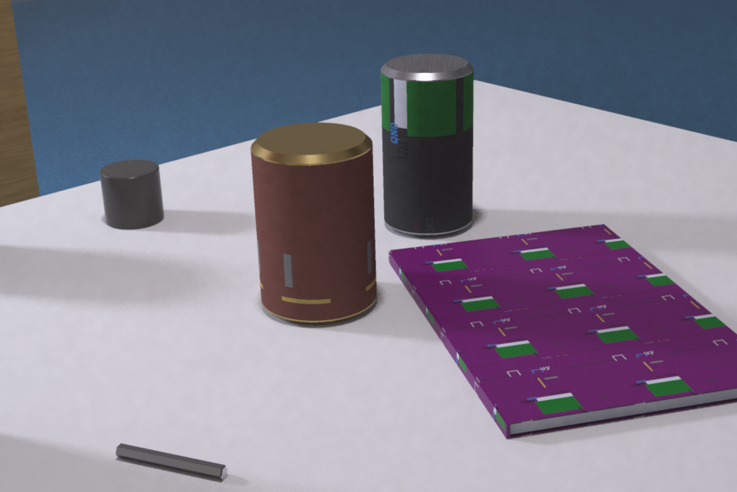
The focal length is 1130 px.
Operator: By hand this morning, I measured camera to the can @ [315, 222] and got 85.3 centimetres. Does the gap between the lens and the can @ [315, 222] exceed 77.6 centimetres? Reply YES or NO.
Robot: YES
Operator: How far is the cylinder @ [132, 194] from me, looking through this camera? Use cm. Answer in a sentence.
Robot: Along the camera's viewing axis, the cylinder @ [132, 194] is 107.8 centimetres out.
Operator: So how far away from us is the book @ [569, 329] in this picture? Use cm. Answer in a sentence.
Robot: Seen from the camera, the book @ [569, 329] lies at a depth of 84.8 centimetres.
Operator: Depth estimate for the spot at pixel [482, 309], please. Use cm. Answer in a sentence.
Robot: The spot at pixel [482, 309] has a depth from the camera of 88.4 centimetres.
